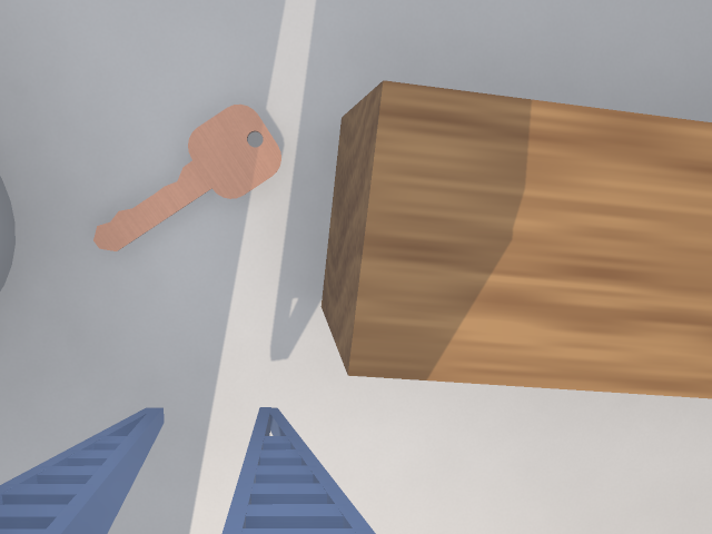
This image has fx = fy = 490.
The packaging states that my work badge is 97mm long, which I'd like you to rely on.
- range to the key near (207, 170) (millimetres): 120
